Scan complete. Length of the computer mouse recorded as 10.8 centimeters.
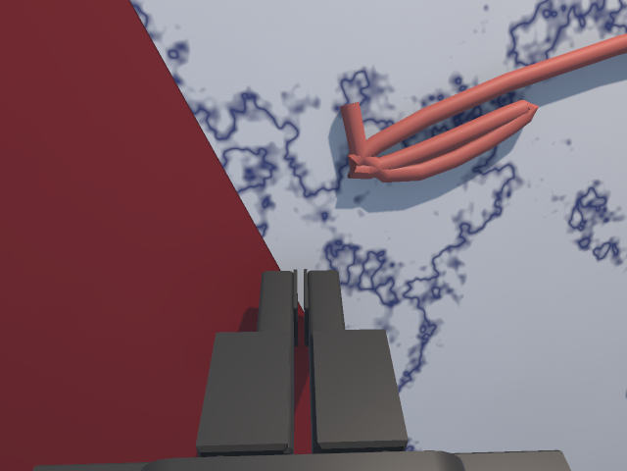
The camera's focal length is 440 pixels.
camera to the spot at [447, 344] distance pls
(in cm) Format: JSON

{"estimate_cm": 17.4}

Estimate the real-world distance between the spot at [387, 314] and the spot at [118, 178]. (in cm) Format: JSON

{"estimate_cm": 10.5}

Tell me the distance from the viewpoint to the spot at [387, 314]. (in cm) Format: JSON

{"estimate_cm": 16.7}

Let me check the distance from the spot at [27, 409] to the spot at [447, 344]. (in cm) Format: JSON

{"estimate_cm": 15.5}

